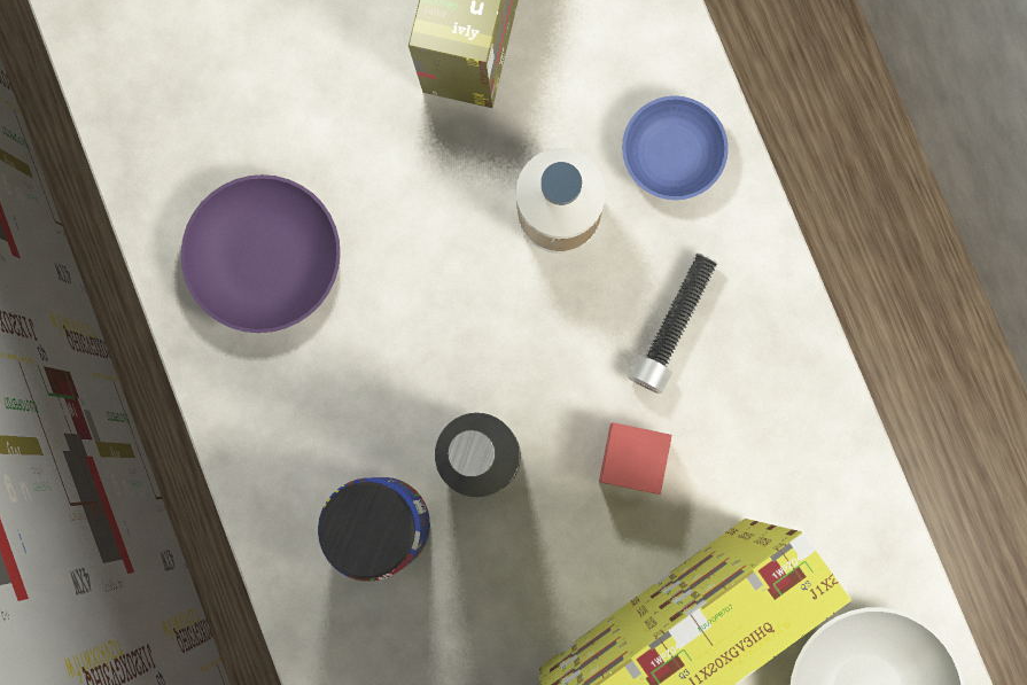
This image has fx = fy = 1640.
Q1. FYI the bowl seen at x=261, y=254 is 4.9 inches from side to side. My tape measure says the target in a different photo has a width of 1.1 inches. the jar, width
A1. 3.2 inches

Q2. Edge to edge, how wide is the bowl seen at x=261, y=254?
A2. 4.9 inches wide.

